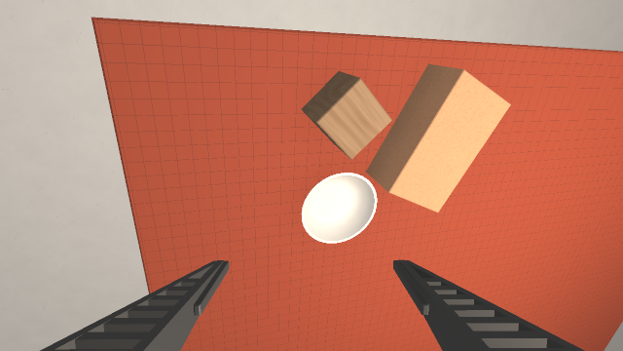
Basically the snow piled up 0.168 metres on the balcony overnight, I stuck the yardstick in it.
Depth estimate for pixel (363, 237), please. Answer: It's roughly 0.395 metres from the lens.
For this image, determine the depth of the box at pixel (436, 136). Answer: Roughly 0.297 metres.
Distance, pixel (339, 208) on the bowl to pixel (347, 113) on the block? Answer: About 0.132 metres apart.
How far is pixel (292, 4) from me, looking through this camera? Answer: Estimated at 0.881 metres.
